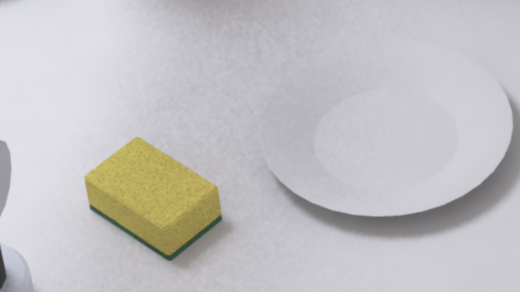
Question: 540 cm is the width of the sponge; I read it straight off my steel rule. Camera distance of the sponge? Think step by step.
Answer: 540 cm can't be right, so I'll go by the picture.
Real size: about 7.4 cm
Endpoints: (128, 235), (177, 161)
Apparent size = sqrt((177 - 128)^2 + (235 - 161)^2) = 89 px
Focal length: about 2610 px
Distance = focal length * real size / apparent size = 2610 * 7.4 / 89 = 217.0 cm
